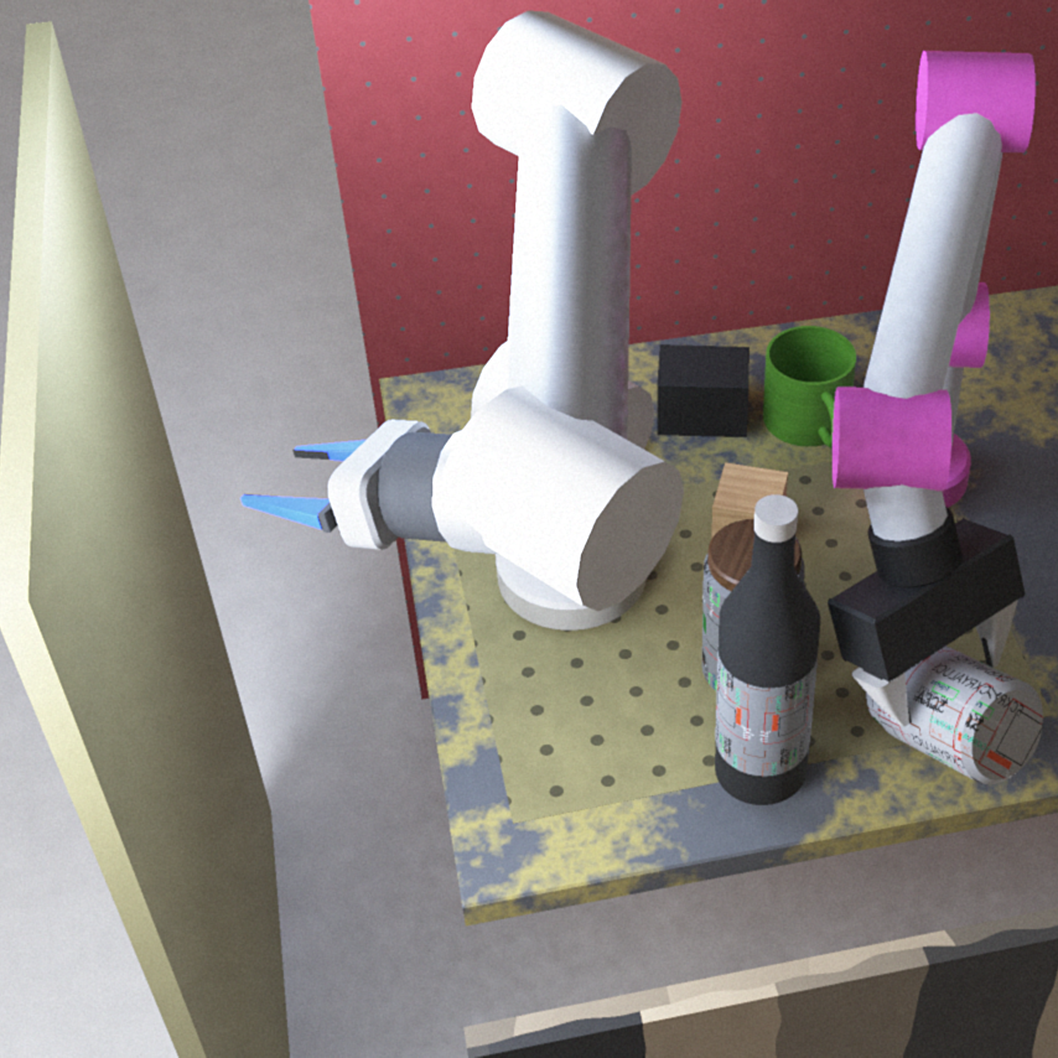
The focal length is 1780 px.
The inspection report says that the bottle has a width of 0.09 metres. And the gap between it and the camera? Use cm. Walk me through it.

Physical size: about 9.0 cm (your figure)
Edge pixels: (719, 648), (817, 651)
Size in pixels = sqrt((817 - 719)^2 + (651 - 648)^2) = 98 px
Distance = focal length * physical size / size in pixels = 1780 * 9.0 / 98 = 163.5 cm
